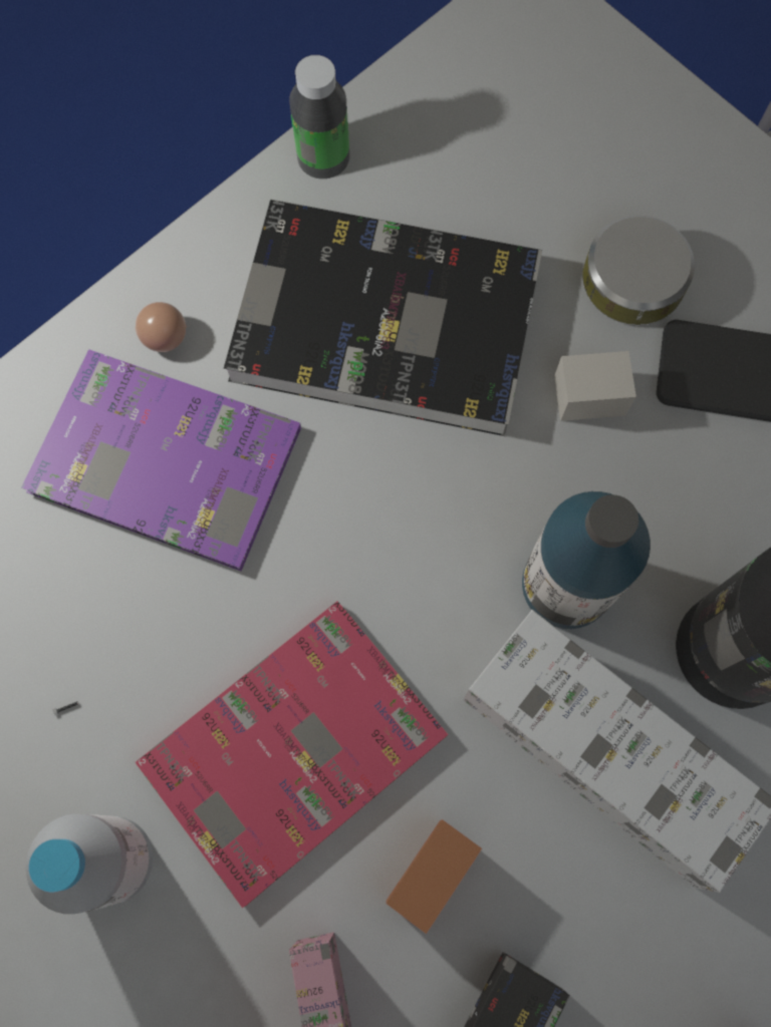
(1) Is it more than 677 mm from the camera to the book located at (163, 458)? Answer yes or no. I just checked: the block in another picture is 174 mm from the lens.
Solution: yes
